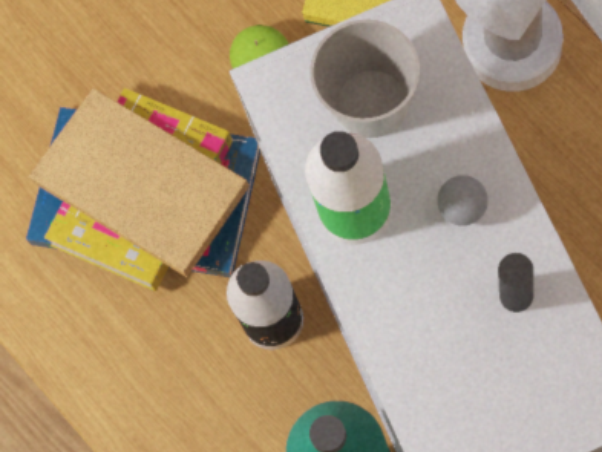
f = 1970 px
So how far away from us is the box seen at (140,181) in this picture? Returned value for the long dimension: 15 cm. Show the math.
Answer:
Actual size ≈ 15.0 cm, as given
Edges: (61, 133), (217, 229)
Size in pixels = √((217 − 61)² + (229 − 133)²) = 183 px
Depth = focal length × actual size ÷ size in pixels = 1970 × 15.0 ÷ 183 = 161.5 cm
